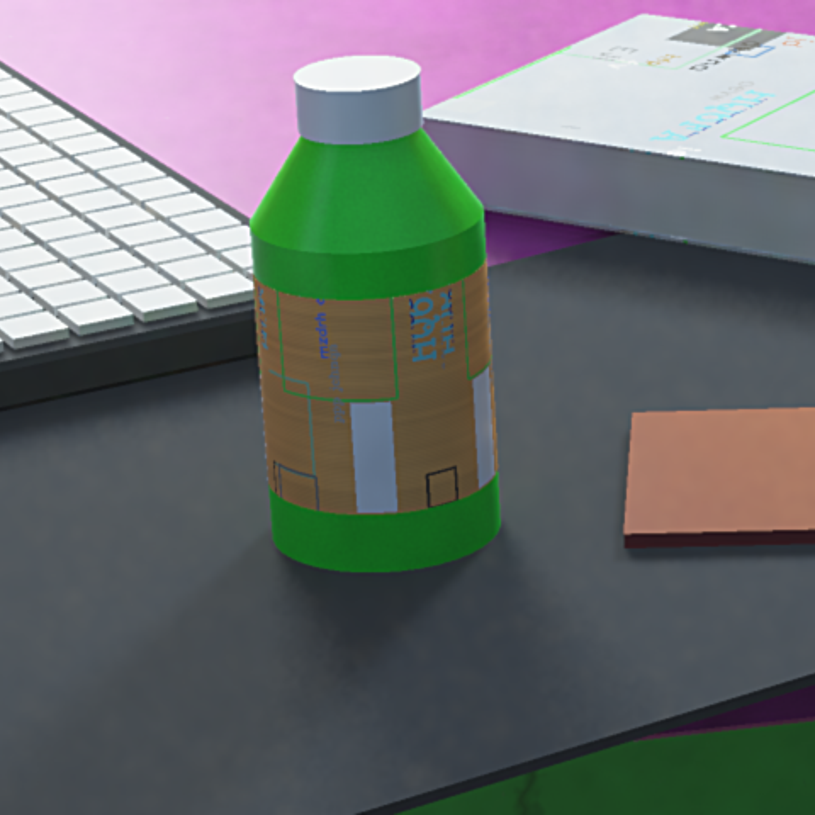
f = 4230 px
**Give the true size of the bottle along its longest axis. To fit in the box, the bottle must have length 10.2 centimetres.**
About 12.3 centimetres

